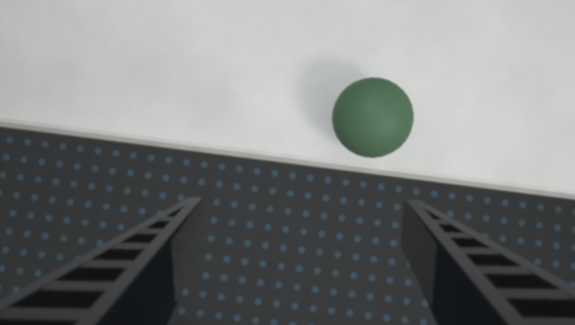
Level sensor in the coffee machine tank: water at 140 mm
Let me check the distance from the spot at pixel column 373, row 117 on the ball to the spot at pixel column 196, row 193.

982 mm

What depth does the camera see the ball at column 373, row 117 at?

211 mm

